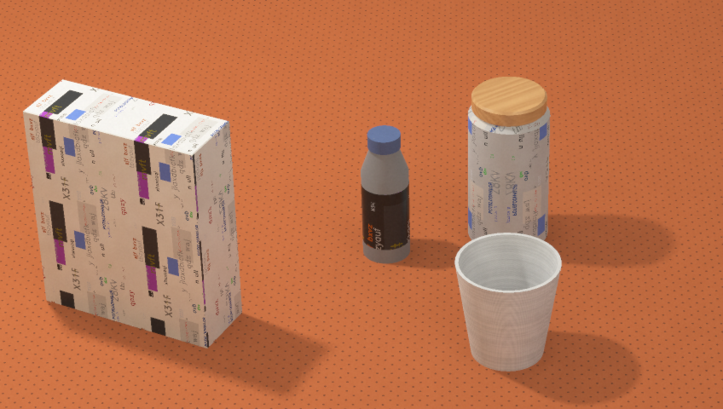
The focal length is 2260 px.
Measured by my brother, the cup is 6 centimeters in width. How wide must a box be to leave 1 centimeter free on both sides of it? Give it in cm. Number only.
8
